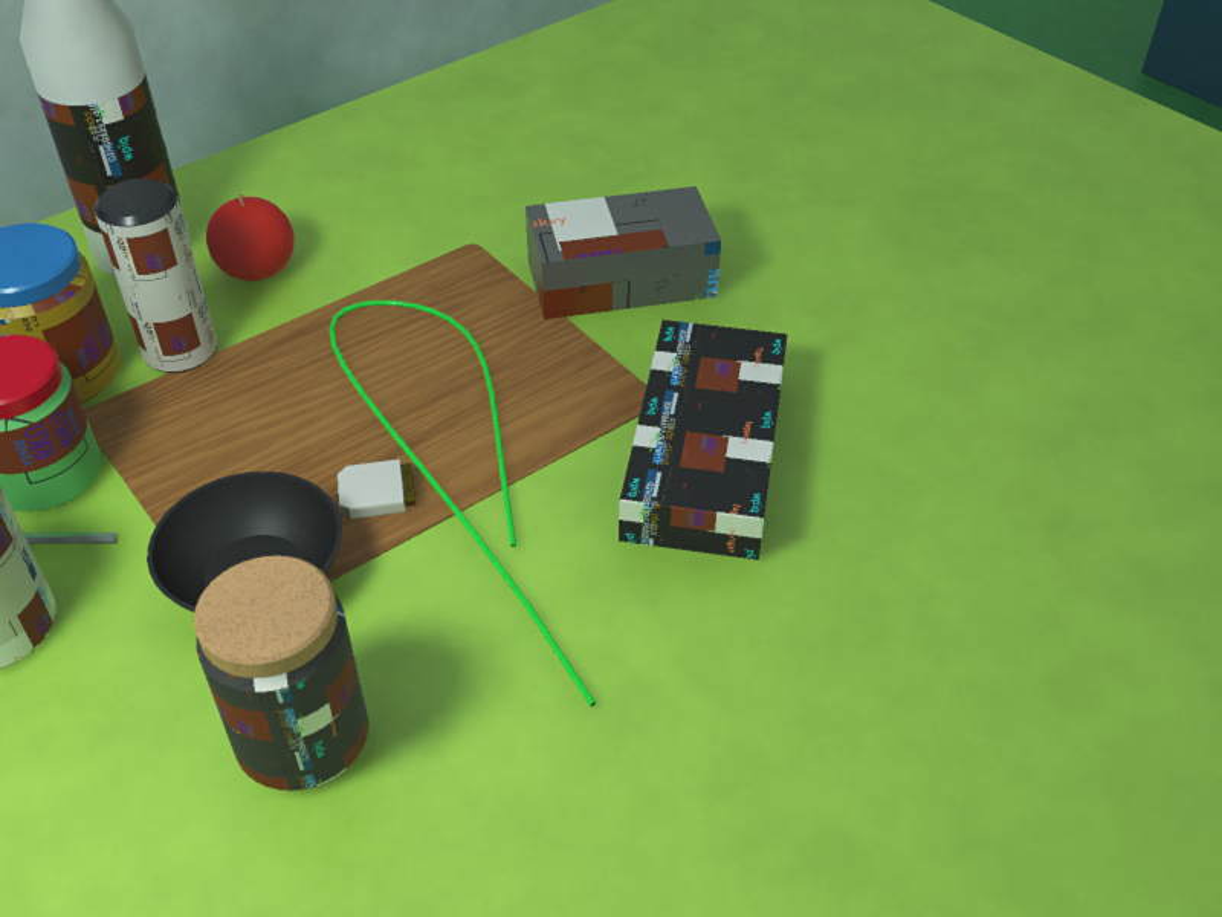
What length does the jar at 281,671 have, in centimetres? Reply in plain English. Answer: That's around 12.8 cm.
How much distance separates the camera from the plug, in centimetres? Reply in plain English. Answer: It's roughly 83.3 cm from the lens.
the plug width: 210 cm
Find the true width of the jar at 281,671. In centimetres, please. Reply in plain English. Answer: I'd estimate 7 cm.
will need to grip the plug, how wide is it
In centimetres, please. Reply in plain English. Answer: It looks closer to 4.7 cm, so I'd double-check that 210 cm.
